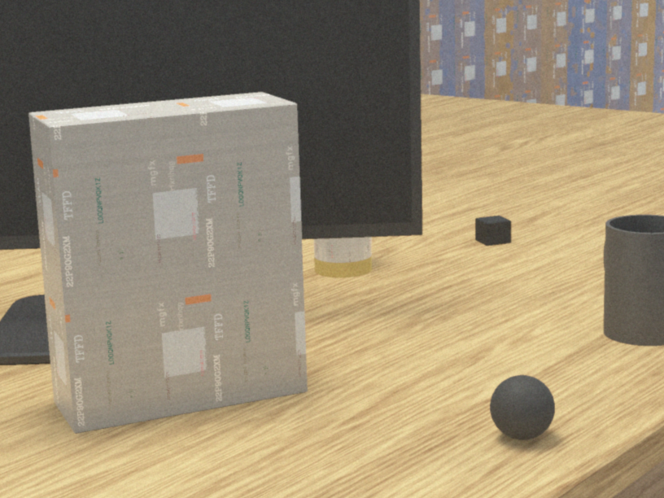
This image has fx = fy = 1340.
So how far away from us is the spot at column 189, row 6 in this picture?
About 107.4 cm.
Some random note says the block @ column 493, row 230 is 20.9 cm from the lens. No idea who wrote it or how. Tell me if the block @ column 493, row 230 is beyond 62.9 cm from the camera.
Yes.
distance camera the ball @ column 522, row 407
About 86.4 cm.
